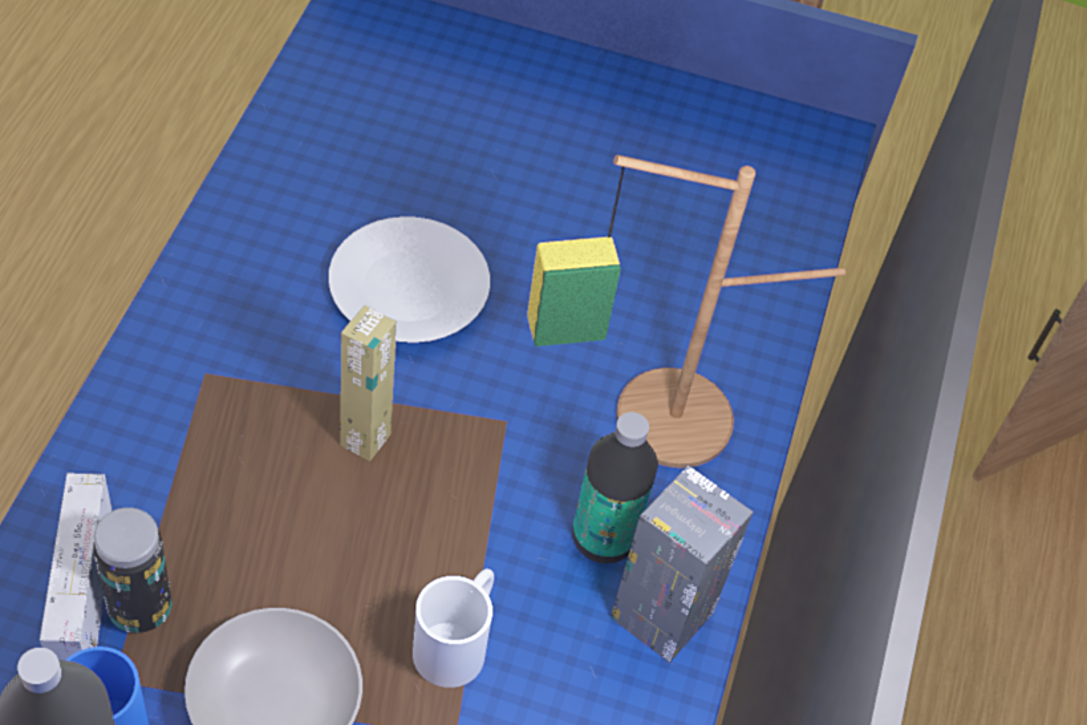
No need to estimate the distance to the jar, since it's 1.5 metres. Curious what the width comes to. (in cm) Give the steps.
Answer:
Depth: about 150.0 cm (as stated)
Opposite edges: (100, 576), (165, 563)
Apparent size = sqrt((165 - 100)^2 + (576 - 563)^2) = 66 px
Focal length: about 1660 px
Physical size = depth * apparent size / focal length = 150.0 * 66 / 1660 = 6.0 cm
